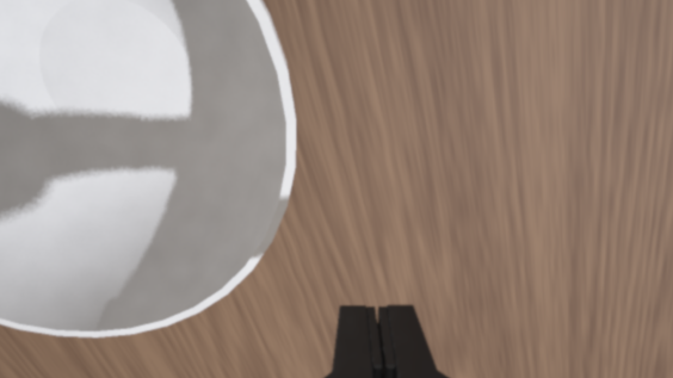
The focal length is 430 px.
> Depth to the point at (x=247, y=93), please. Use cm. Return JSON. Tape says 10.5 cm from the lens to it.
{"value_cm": 10.5}
